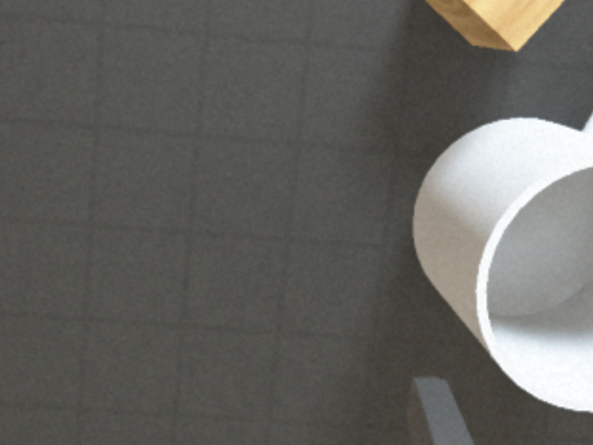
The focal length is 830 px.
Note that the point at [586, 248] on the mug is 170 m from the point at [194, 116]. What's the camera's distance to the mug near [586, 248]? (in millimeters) 352 mm
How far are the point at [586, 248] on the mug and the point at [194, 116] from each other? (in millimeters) I think there's been a mix-up: it looks like 169 mm, not 170 m.
